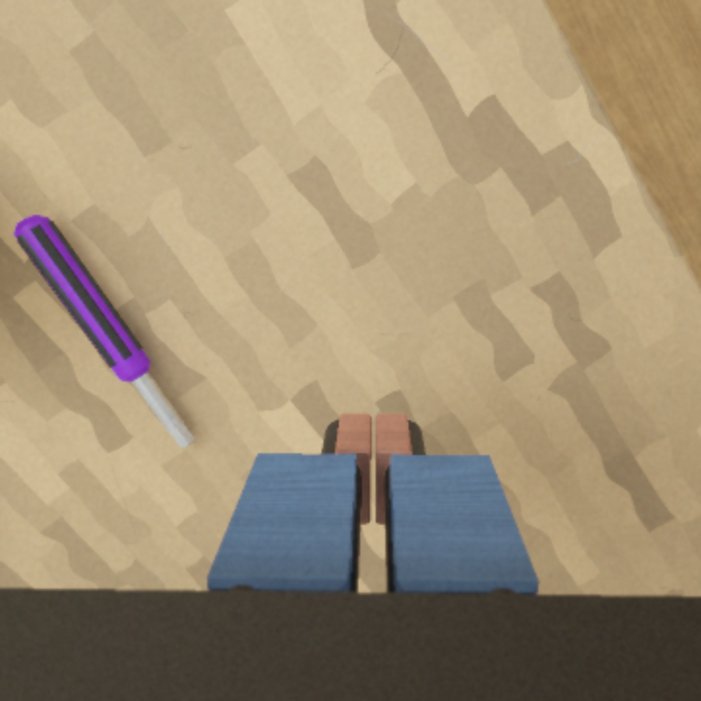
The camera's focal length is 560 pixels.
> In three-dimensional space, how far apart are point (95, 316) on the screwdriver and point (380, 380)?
approx. 126 mm
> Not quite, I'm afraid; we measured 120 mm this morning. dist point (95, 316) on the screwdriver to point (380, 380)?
120 mm
